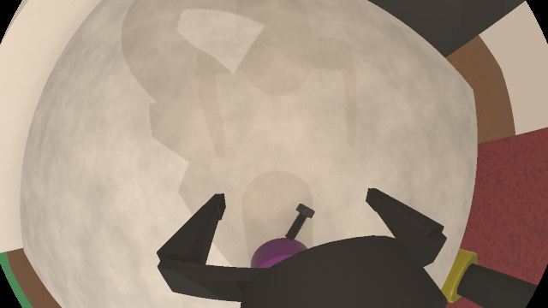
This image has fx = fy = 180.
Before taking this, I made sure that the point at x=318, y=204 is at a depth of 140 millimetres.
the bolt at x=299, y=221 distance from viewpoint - 129 millimetres
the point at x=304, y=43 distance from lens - 158 millimetres
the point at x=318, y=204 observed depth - 140 millimetres
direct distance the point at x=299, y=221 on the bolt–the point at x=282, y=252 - 30 millimetres
